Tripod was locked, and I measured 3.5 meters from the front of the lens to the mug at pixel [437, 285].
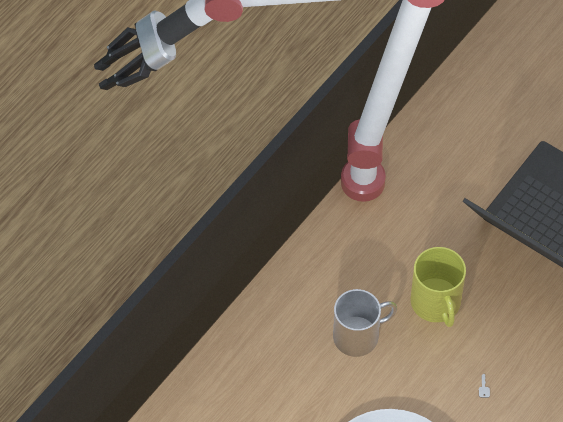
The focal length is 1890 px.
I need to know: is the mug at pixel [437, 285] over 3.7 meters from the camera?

no

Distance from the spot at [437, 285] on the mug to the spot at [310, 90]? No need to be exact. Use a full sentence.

The spot at [437, 285] on the mug and the spot at [310, 90] are 1.4 meters apart.

